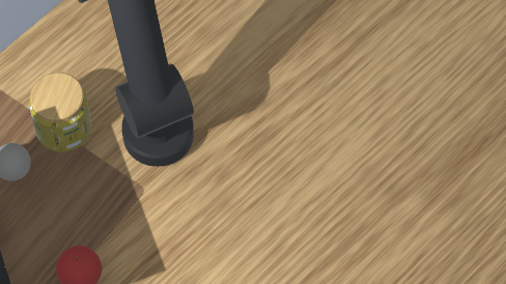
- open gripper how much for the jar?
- Roughly 0.08 meters
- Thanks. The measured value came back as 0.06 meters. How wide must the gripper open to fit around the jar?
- 0.06 meters
